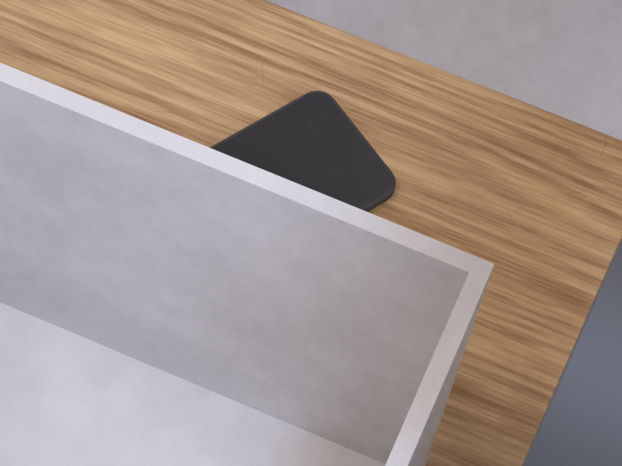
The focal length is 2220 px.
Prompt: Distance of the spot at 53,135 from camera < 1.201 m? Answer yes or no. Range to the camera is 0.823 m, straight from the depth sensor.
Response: yes

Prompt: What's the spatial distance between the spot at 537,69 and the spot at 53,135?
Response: roughly 1.269 m

